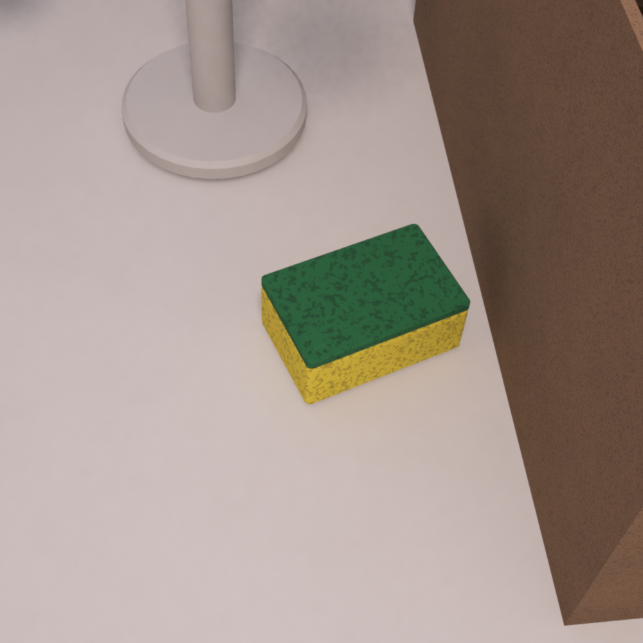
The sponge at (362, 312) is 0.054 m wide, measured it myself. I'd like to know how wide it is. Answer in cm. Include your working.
Real size = 5.4 cm (as stated)
No estimate is needed, so the answer is 5.4 cm.
